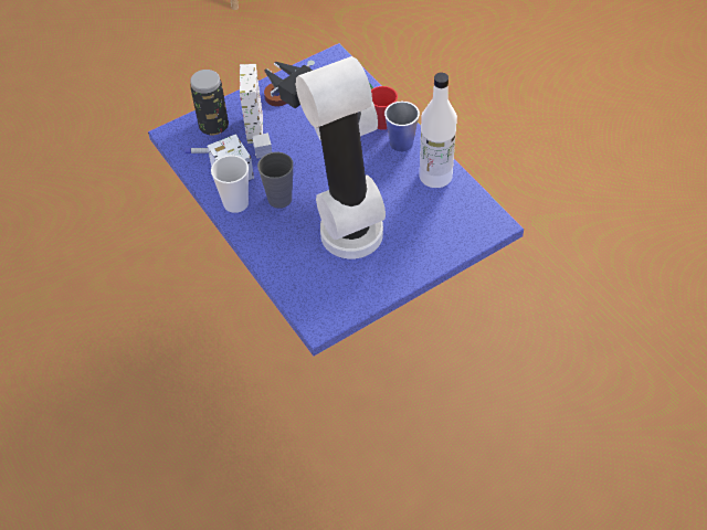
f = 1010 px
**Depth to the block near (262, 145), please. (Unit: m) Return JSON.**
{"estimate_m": 2.34}

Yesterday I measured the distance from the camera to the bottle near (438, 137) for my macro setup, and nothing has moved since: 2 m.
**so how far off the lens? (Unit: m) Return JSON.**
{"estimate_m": 2}

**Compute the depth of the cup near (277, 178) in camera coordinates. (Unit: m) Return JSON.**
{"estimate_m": 2.01}

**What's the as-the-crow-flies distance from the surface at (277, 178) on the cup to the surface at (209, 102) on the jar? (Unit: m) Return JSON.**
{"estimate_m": 0.27}

